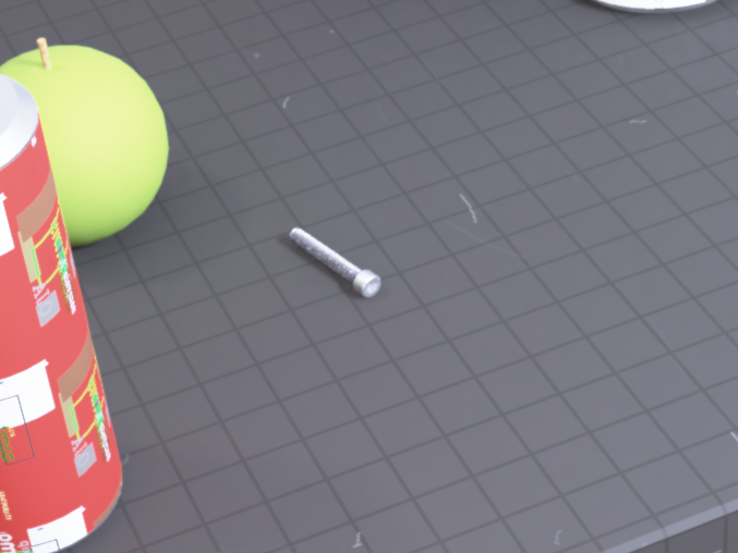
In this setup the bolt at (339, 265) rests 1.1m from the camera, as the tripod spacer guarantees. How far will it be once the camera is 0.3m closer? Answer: 0.8m
